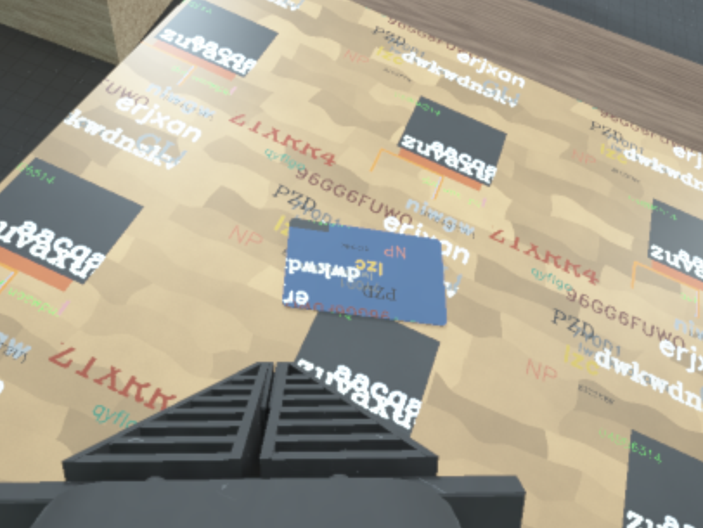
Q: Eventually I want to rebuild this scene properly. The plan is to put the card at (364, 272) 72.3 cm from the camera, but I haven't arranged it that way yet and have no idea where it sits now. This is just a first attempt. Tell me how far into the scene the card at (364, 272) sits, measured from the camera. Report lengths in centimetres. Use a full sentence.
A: The distance from the camera to the card at (364, 272) is 27 cm.
